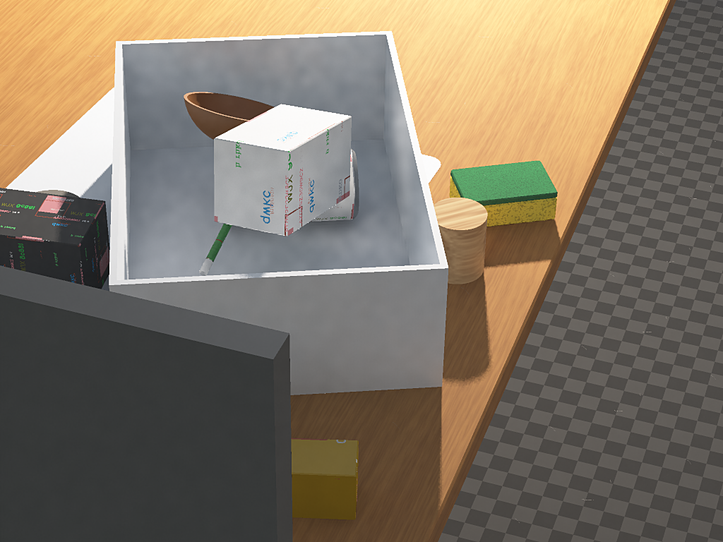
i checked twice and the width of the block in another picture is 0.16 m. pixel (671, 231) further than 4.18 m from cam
No.

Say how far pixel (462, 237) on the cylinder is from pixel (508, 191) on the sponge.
0.11 m.

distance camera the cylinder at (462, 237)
1.47 m.

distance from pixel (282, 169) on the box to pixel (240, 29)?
0.53 m.

